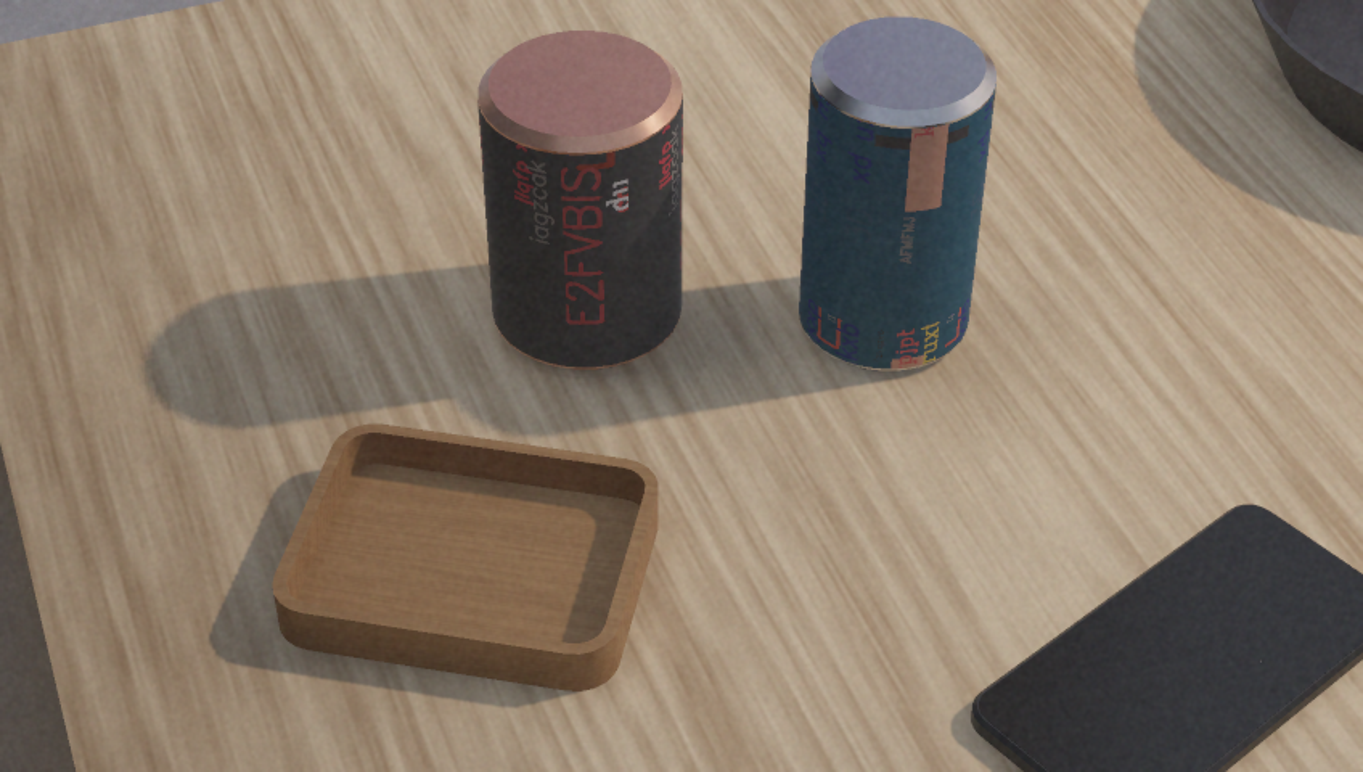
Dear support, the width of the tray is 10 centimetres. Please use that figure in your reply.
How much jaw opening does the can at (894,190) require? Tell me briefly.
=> 5.3 centimetres wide.
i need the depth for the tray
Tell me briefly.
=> 66.2 centimetres.
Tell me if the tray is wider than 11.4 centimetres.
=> Nope.
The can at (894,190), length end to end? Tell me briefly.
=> 11 centimetres end to end.
